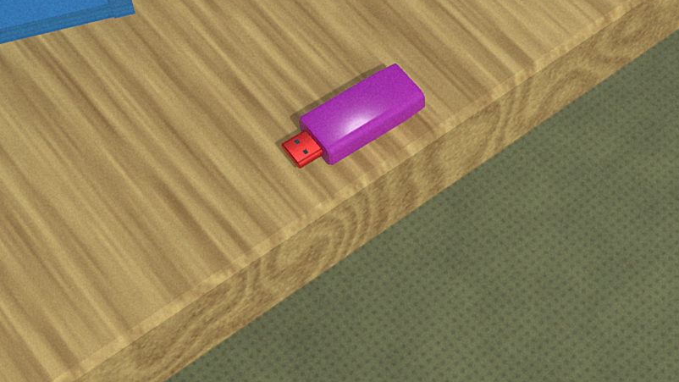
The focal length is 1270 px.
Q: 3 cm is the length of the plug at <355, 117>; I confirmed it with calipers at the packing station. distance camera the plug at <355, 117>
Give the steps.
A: Real size ≈ 3.0 cm, as given
Edges: (289, 157), (413, 82)
Size in pixels = √((413 − 289)² + (157 − 82)²) = 145 px
Depth = focal length × real size / size in pixels = 1270 × 3.0 / 145 = 26.3 cm
